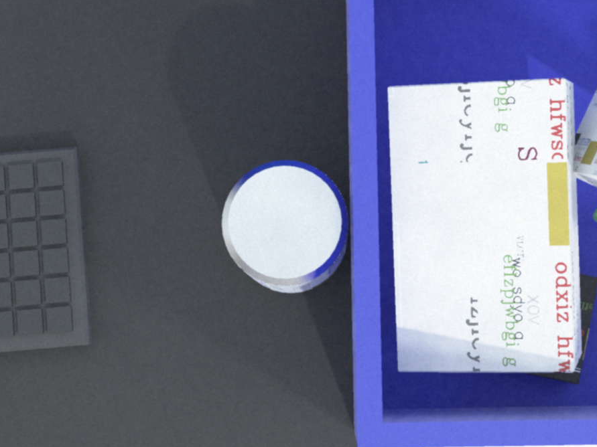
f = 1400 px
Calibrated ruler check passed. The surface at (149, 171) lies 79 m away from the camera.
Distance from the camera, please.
About 0.929 m, going by the photo. Is 79 m a typo?
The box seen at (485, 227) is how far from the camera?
Approx. 0.779 m
